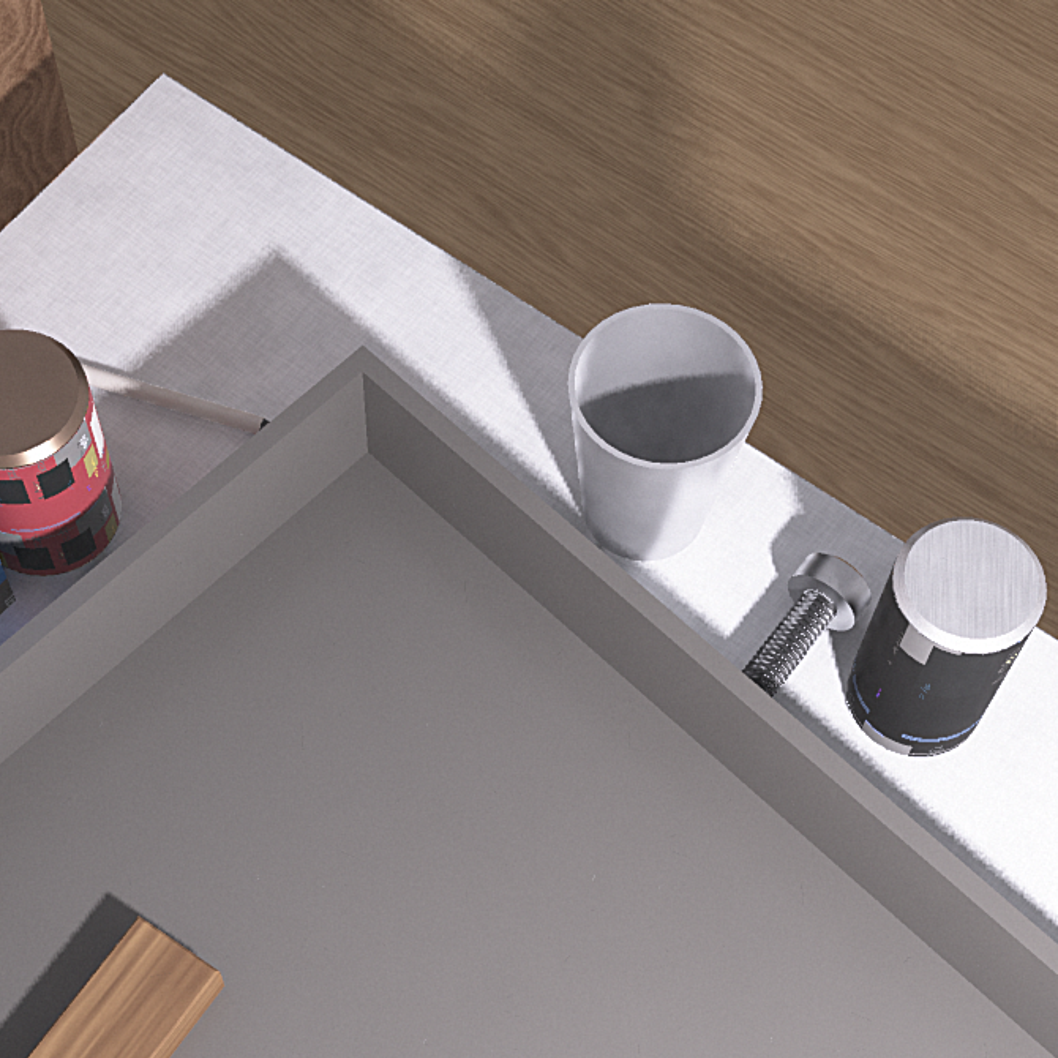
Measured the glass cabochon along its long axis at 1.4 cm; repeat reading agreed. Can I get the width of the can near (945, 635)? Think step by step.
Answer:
Depth ≈ 90.8 cm
Endpoints: (878, 605), (1008, 670)
Apparent size = √((1008 − 878)² + (670 − 605)²) = 145 px
Focal length ≈ 2070 px
Actual size = depth × apparent size ÷ focal length = 90.8 × 145 ÷ 2070 = 6.4 cm
